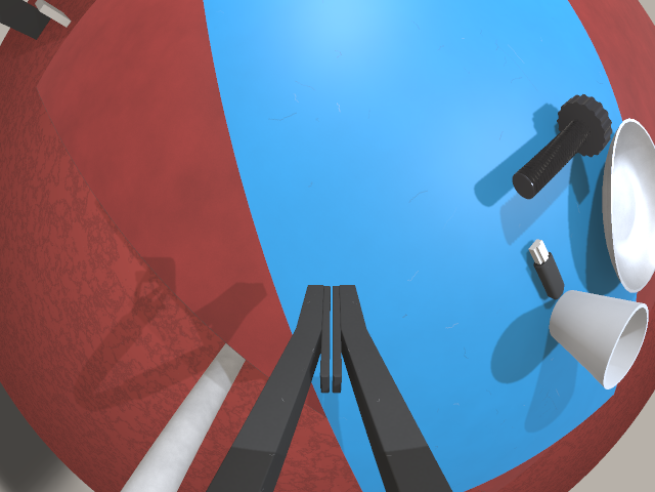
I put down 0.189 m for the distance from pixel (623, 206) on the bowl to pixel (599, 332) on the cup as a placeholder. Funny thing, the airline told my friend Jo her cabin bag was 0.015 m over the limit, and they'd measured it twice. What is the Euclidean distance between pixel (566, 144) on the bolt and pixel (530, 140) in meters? 0.033 m
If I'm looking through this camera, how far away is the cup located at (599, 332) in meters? 0.11 m
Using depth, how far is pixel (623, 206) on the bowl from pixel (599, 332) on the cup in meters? 0.164 m
